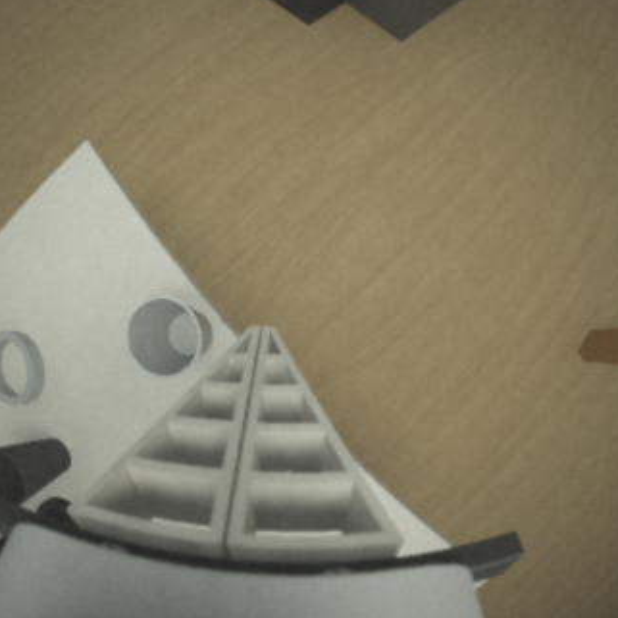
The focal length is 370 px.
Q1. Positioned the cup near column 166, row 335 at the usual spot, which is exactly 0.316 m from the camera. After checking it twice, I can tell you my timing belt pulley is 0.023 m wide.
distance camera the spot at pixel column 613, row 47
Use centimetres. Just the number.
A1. 86

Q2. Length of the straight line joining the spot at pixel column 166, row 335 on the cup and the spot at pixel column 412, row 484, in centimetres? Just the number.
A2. 76.5

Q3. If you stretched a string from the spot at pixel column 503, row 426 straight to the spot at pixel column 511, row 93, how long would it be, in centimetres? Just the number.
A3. 92.7

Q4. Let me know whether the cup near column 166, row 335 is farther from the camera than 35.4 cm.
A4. no

